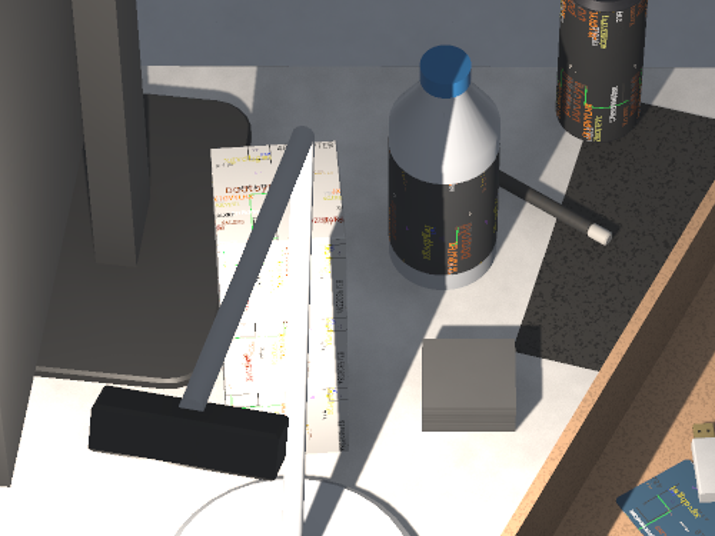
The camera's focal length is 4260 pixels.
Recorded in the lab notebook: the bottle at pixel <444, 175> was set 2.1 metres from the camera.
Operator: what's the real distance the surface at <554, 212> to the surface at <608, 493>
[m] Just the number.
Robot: 0.17
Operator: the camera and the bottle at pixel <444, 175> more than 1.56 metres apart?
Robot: Yep
